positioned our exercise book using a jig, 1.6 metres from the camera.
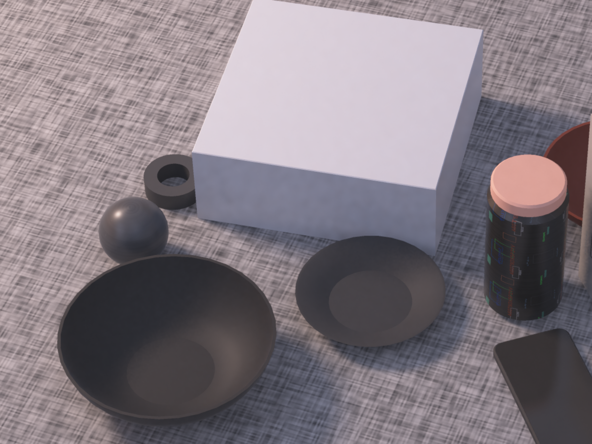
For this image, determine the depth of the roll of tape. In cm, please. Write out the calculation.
Real size ≈ 4.8 cm
Endpoints: (144, 184), (193, 180)
Apparent size = √((193 − 144)² + (184 − 180)²) = 49 px
Focal length ≈ 2380 px
Distance from the camera = focal length × real size ÷ apparent size = 2380 × 4.8 ÷ 49 = 233.1 cm
